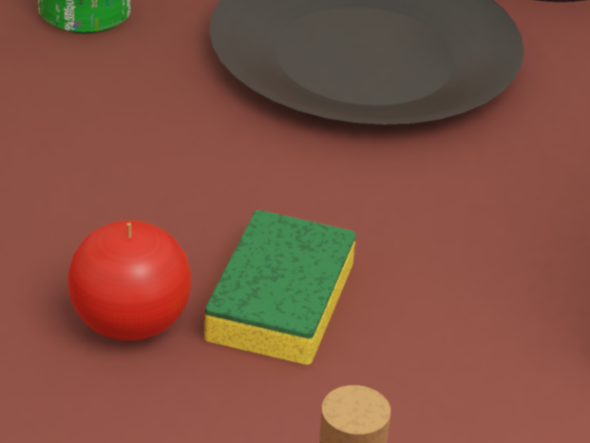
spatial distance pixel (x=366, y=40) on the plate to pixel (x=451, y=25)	8 cm
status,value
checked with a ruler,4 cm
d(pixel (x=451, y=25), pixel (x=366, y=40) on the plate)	4 cm
